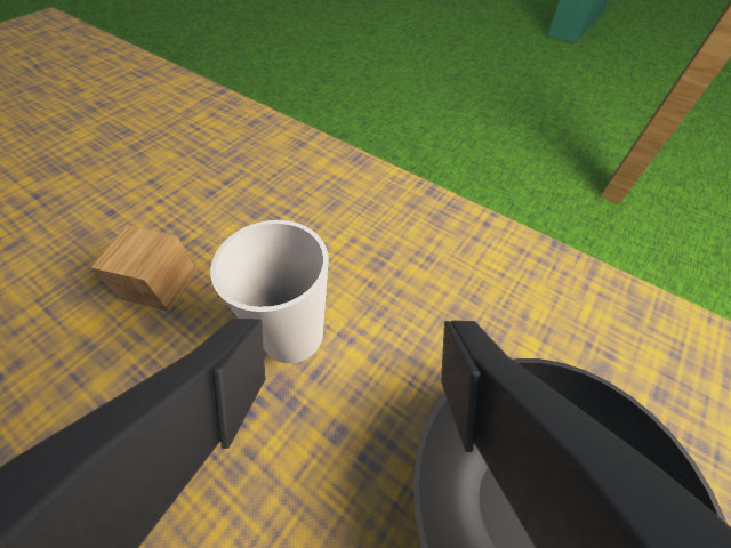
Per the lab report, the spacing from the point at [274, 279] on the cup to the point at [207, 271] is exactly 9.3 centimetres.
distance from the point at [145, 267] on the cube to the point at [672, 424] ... 39.2 centimetres
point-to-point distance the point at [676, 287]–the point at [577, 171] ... 54.8 centimetres
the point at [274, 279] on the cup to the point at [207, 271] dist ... 9.3 centimetres
